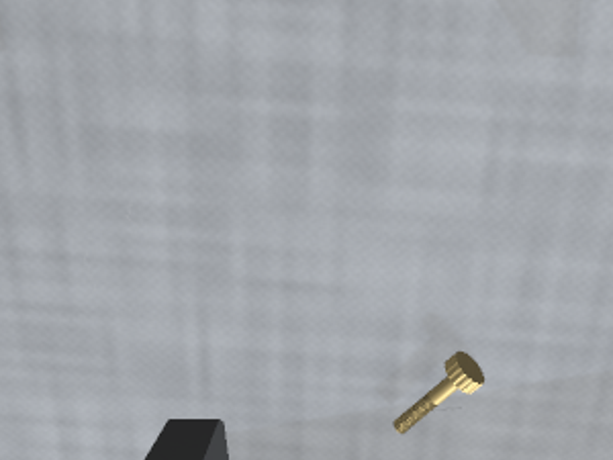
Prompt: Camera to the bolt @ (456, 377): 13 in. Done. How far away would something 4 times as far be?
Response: 52 in

